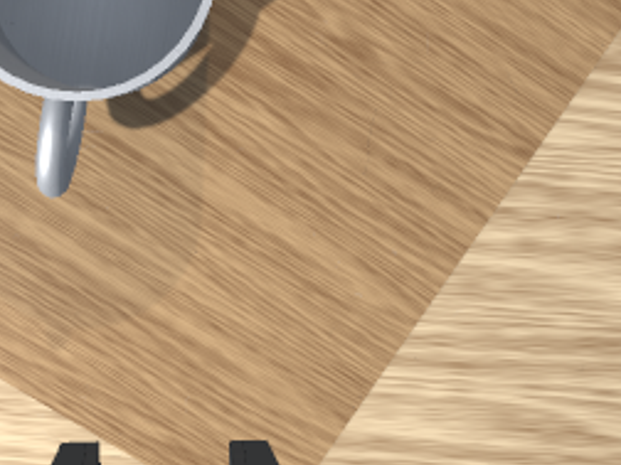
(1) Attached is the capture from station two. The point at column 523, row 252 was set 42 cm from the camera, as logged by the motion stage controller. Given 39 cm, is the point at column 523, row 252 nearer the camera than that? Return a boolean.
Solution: false
